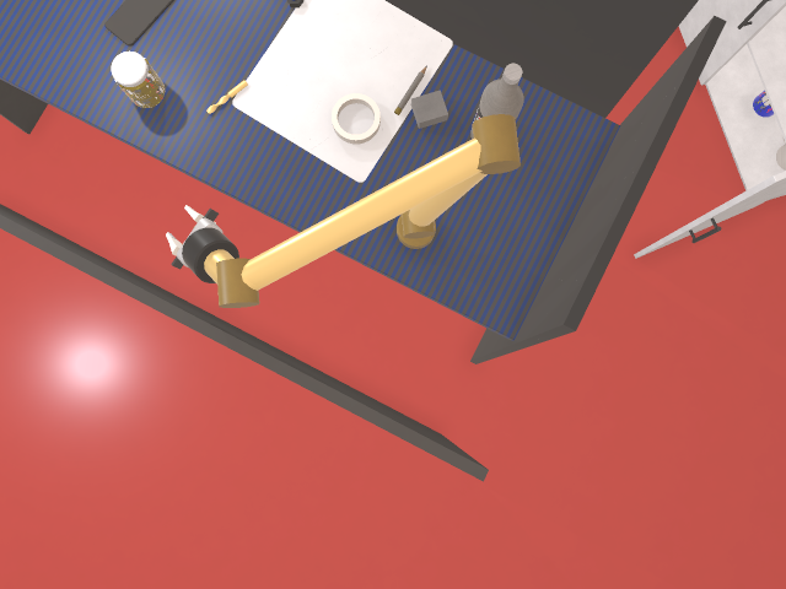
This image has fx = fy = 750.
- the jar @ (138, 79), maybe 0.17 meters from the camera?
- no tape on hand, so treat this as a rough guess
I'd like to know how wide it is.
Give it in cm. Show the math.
Depth: about 144.8 cm
Edges: (124, 90), (151, 67)
Size in pixels = sqrt((151 - 124)^2 + (90 - 67)^2) = 35 px
Real size = depth * size in pixels / focal length = 144.8 * 35 / 750 = 6.8 cm
